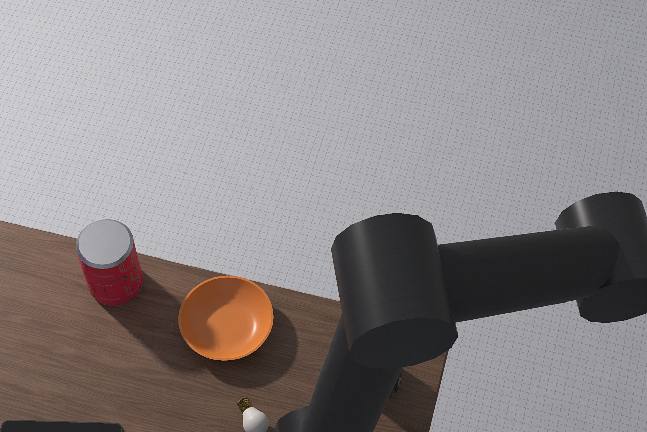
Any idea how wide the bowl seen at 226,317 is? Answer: The physical width of the bowl seen at 226,317 comes out to 12 centimeters.
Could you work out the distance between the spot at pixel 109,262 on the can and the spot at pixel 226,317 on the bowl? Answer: The segment joining the spot at pixel 109,262 on the can and the spot at pixel 226,317 on the bowl has a length of 18 centimeters.
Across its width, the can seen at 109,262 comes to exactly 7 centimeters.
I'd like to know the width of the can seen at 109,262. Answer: The can seen at 109,262 measures 7 centimeters across.
